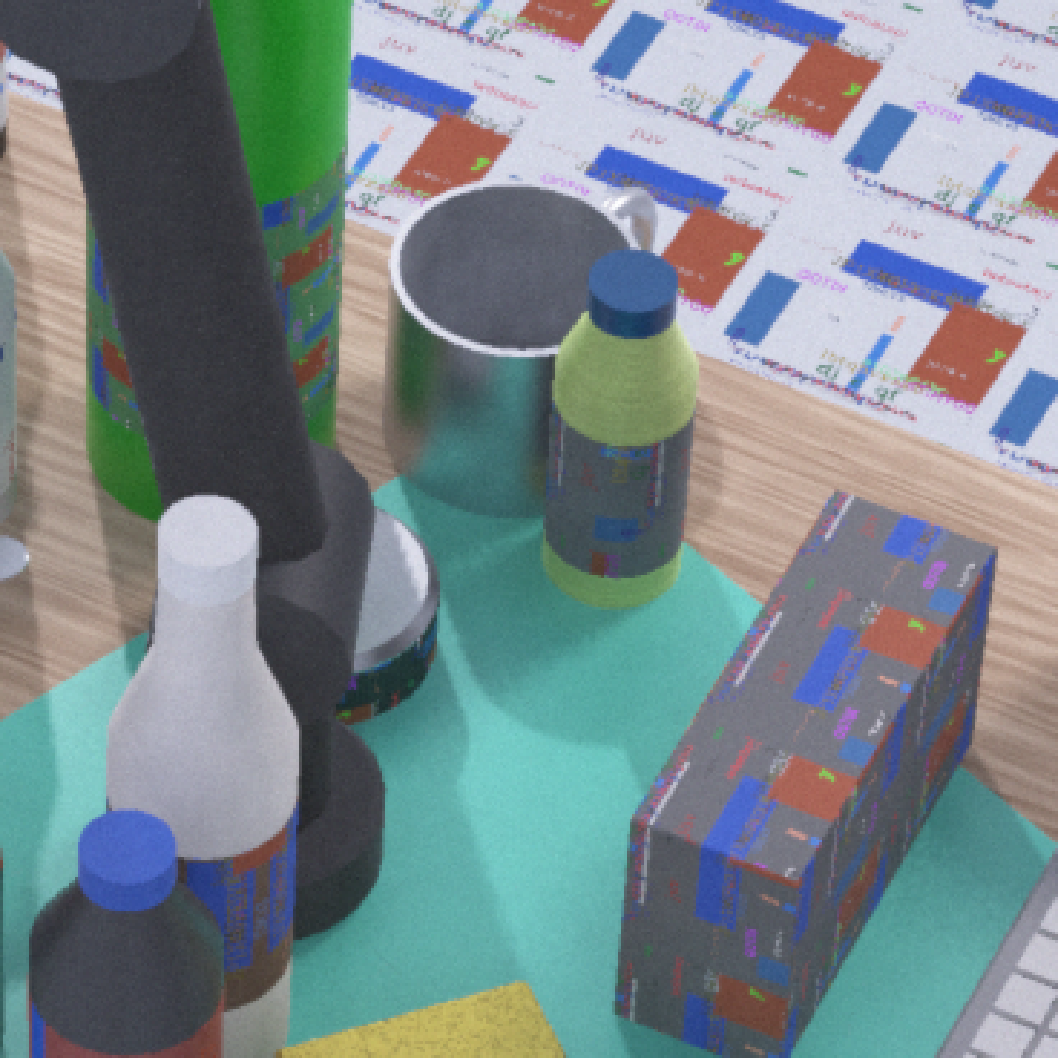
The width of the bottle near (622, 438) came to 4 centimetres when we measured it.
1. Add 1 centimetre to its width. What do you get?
Going by the figure you gave, it's 5 centimetres.
